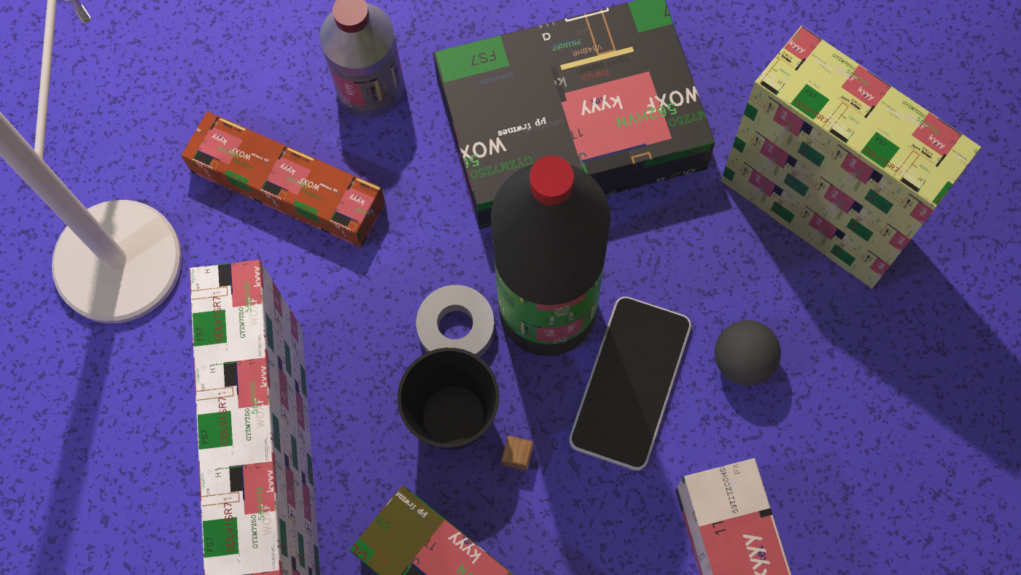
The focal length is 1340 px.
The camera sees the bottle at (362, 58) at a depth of 116.1 cm.
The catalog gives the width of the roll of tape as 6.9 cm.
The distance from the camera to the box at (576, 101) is 121.8 cm.
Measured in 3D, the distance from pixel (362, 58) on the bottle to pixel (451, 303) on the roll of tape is 23.1 cm.
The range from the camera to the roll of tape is 120.7 cm.
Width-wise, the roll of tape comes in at 6.9 cm.
